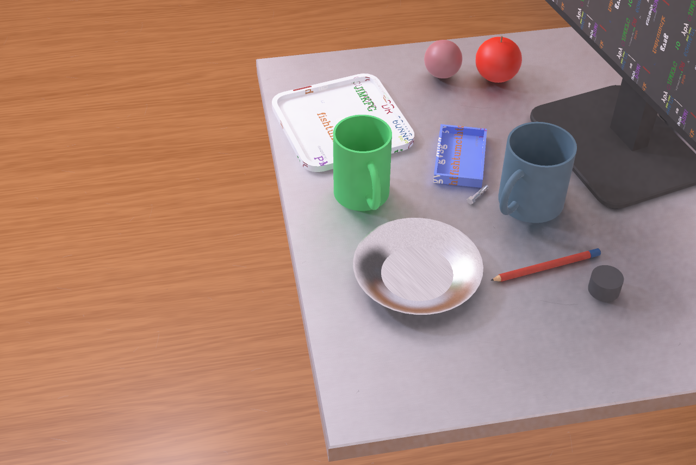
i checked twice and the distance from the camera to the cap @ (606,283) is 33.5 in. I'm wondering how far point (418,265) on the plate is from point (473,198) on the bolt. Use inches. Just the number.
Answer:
4.1
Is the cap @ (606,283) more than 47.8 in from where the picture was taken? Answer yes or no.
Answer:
no
